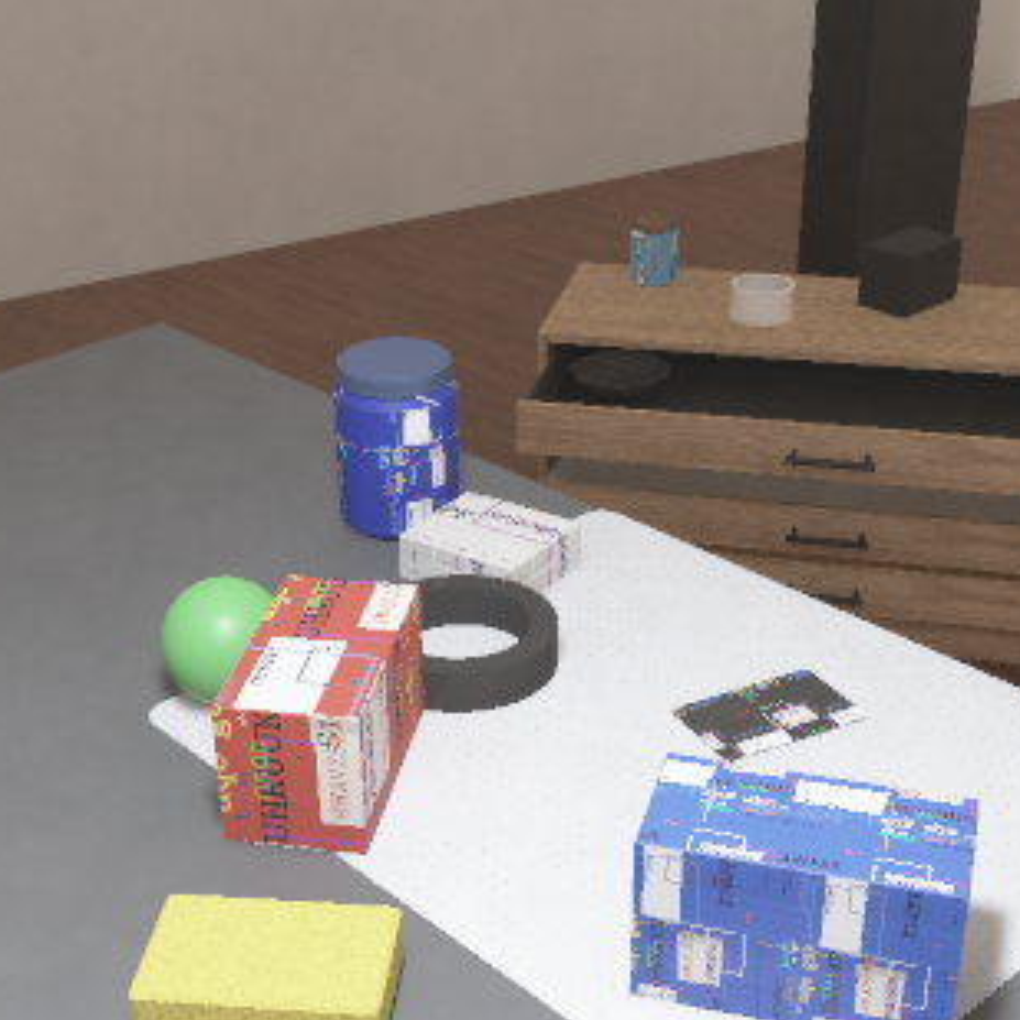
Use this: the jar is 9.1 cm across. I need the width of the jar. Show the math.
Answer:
True span ≈ 9.1 cm (as stated)
Answer: 9.1 cm
